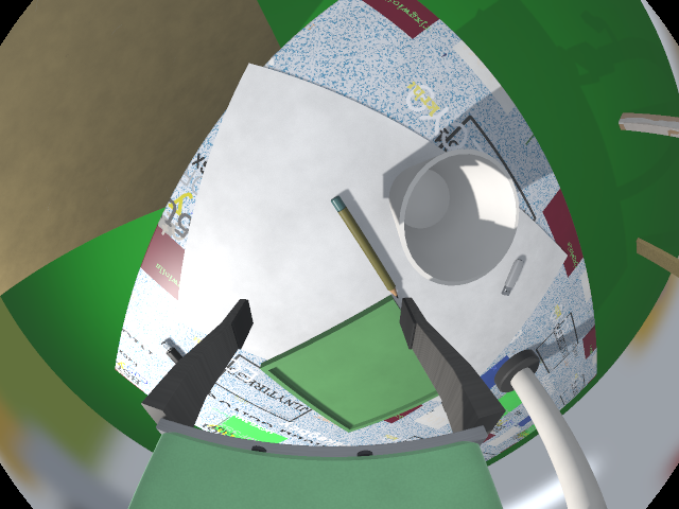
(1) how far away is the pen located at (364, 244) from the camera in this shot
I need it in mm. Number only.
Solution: 225
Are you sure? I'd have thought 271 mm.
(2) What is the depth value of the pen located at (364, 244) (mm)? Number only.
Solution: 225
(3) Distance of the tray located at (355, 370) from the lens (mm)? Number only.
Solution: 295
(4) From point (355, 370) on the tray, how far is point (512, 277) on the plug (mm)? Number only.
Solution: 228
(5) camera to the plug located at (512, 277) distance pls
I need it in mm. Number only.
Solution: 246
